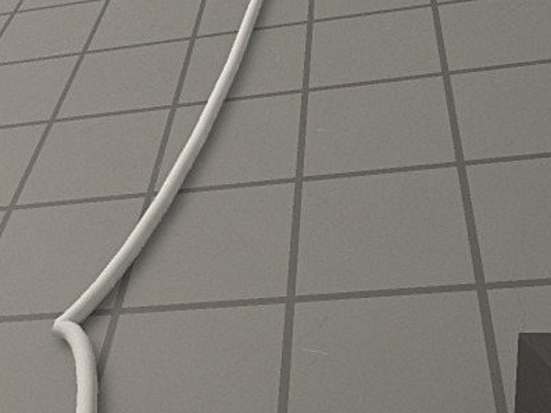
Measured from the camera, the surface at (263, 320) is 21 cm away.
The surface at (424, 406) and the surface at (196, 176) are 11 cm apart.
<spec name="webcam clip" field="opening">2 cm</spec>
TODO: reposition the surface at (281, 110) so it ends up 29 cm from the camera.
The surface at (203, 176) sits 26 cm from the camera.
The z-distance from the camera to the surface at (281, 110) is 28 cm.
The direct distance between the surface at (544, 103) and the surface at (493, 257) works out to 7 cm.
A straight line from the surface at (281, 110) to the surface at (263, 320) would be 9 cm long.
